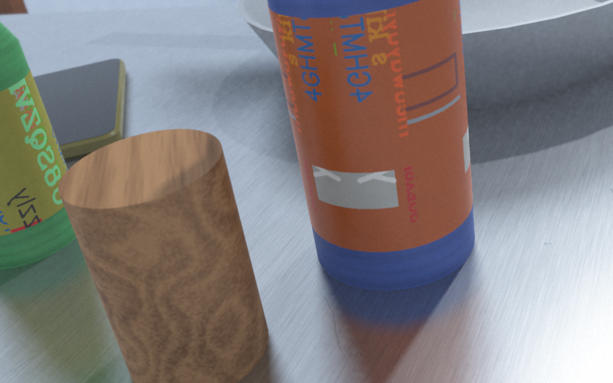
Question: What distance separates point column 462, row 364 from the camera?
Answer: 19.3 centimeters

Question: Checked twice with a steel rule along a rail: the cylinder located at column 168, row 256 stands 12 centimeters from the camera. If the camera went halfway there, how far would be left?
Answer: 6 centimeters

